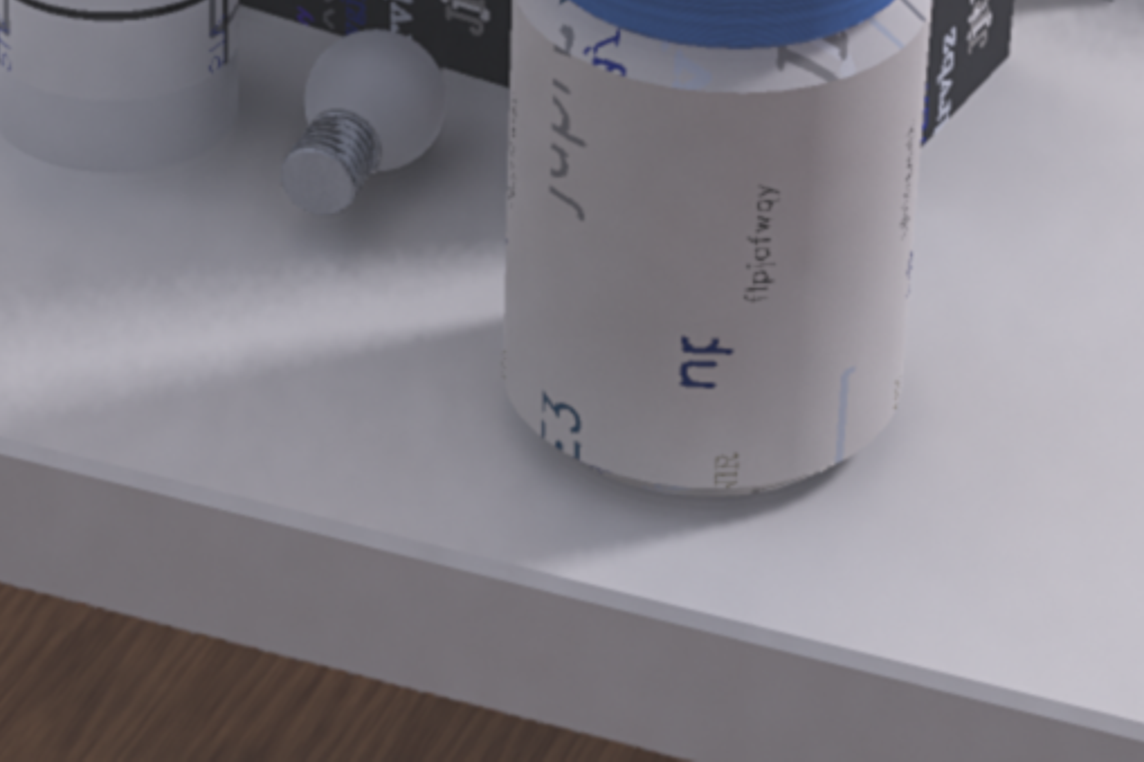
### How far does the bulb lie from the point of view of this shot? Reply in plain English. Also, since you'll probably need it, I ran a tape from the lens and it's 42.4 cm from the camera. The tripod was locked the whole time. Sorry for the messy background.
The z-distance from the camera to the bulb is 42.4 cm.

